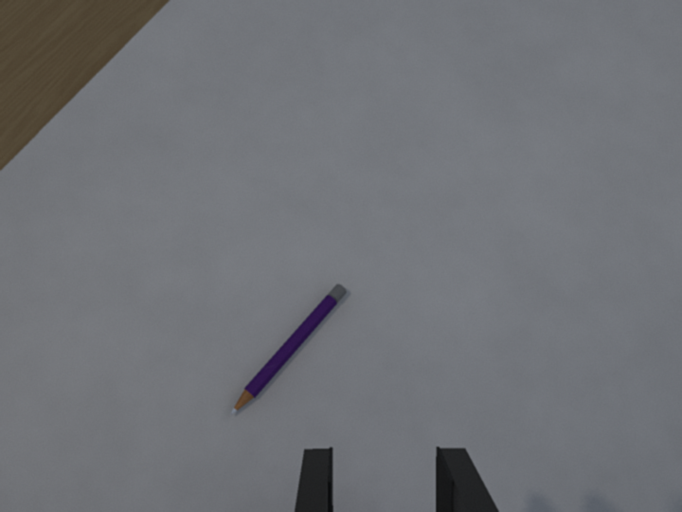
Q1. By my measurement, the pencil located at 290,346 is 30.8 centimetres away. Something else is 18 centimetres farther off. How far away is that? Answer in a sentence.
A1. That comes to 48.8 centimetres.

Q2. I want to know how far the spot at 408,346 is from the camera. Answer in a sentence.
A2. It's 32.5 centimetres away.

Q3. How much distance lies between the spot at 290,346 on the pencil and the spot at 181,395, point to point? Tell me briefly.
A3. Straight line: 6.5 centimetres.

